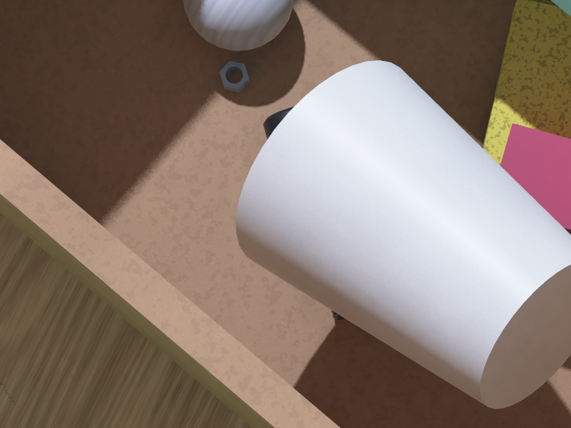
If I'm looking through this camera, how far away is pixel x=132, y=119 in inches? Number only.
31
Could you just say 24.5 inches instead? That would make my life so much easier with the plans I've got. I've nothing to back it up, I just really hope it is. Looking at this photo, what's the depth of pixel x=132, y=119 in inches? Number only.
31
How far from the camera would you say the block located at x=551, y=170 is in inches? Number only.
28.3
